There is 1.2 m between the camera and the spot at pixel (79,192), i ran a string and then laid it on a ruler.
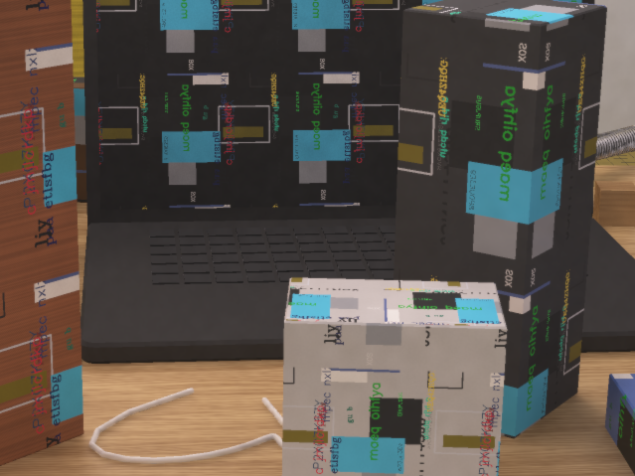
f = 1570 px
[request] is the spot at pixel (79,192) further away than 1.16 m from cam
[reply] Yes
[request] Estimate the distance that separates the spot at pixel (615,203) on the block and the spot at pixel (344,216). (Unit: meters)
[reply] 0.202 m
